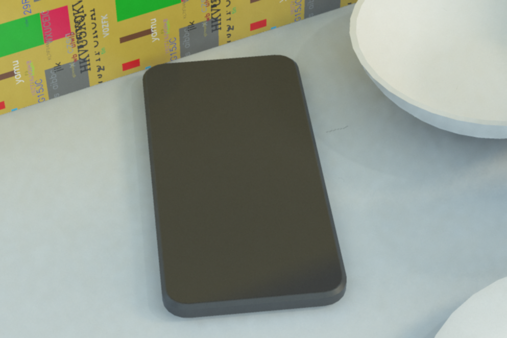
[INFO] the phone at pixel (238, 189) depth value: 527 millimetres.
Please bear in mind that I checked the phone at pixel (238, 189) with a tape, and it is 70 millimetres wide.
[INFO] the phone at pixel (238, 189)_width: 70 millimetres.
